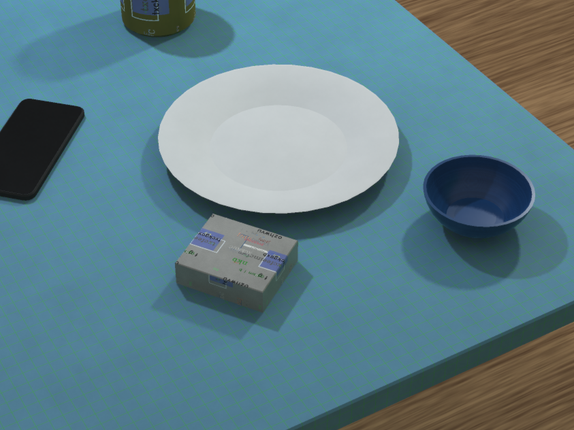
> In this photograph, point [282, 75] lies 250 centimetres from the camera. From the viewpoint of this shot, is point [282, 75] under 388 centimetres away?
Yes
